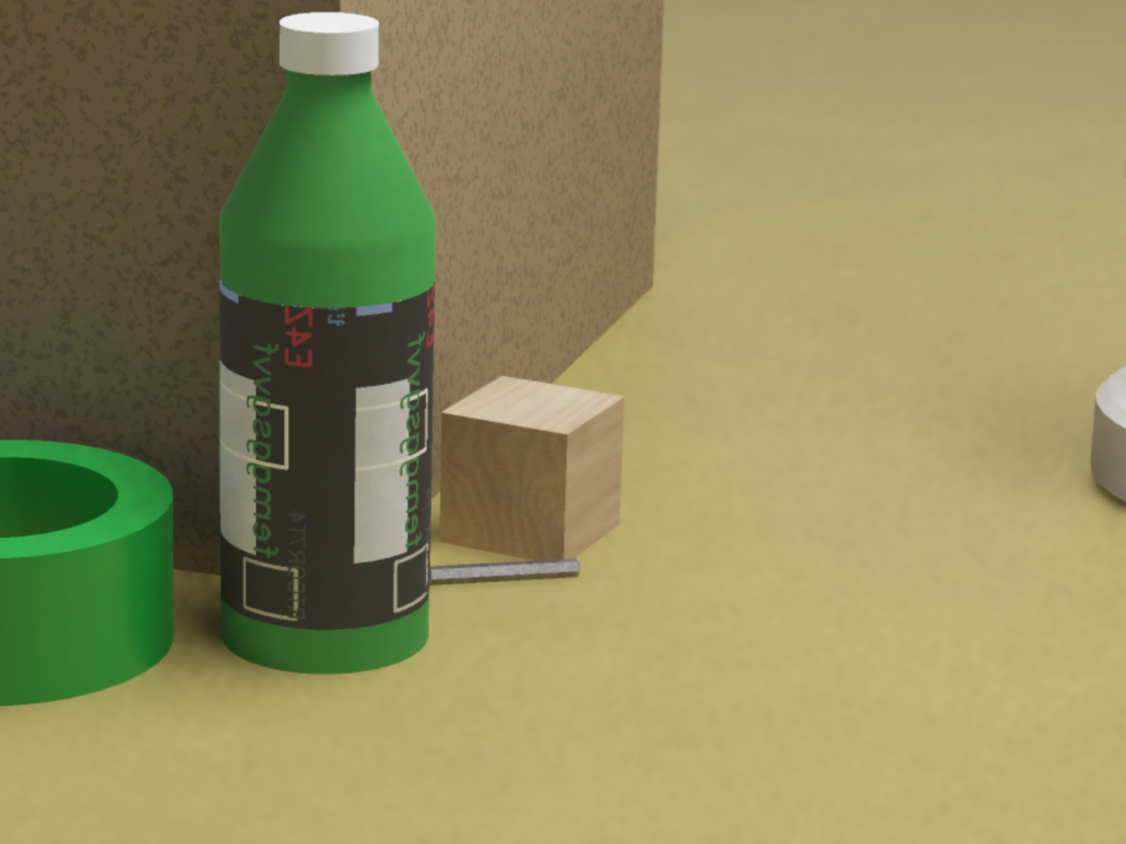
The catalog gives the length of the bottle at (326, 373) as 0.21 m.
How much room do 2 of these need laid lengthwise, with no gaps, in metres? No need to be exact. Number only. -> 0.42
